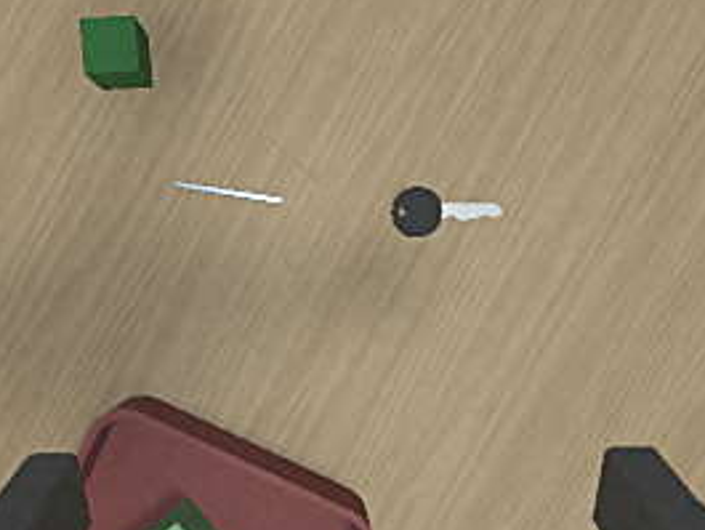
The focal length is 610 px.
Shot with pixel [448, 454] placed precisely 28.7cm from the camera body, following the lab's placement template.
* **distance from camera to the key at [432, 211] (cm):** 28.4
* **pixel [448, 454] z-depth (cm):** 28.7
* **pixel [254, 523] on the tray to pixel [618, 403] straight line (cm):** 18.3
